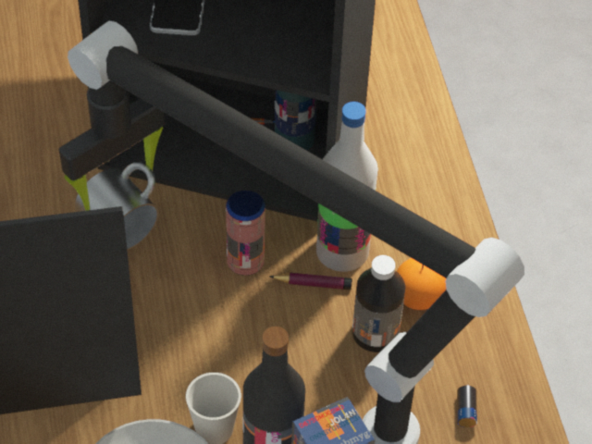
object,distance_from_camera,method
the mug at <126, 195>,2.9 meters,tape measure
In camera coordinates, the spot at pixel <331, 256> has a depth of 2.99 meters.
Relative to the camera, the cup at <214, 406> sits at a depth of 2.8 meters.
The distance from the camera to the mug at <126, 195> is 2.9 meters.
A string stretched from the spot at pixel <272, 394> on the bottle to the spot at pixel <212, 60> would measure 0.67 meters.
